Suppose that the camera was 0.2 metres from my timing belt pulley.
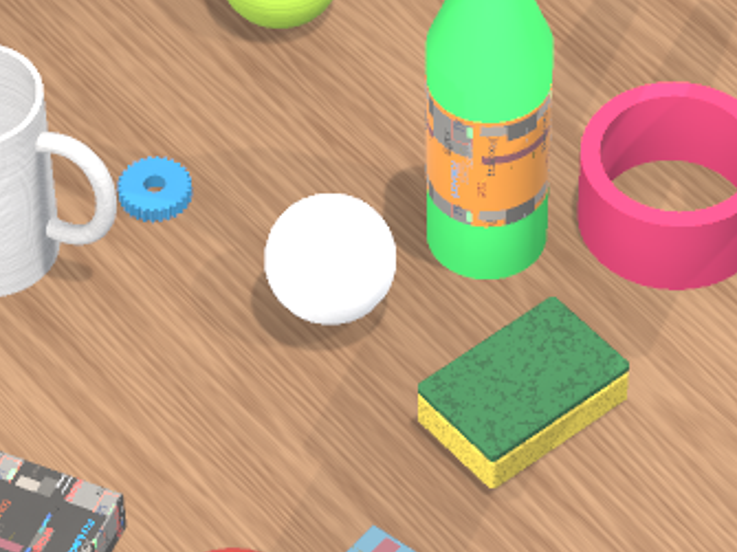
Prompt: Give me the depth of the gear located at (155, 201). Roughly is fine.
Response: 1.9 metres

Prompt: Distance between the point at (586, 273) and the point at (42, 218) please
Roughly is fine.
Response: 0.3 metres

